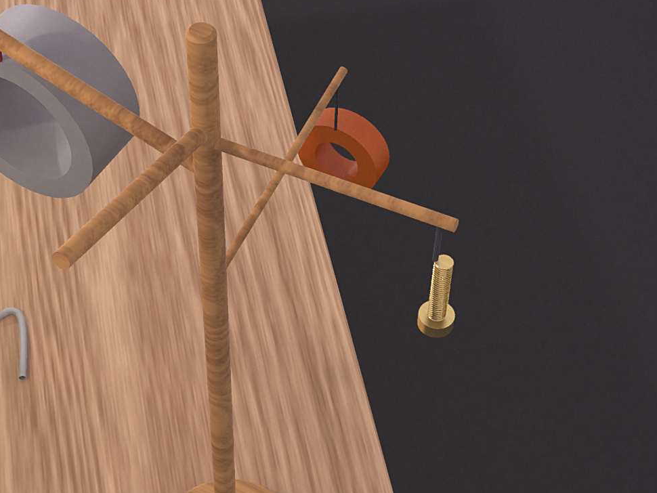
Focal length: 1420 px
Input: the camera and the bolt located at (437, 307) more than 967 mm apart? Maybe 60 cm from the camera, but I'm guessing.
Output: nope
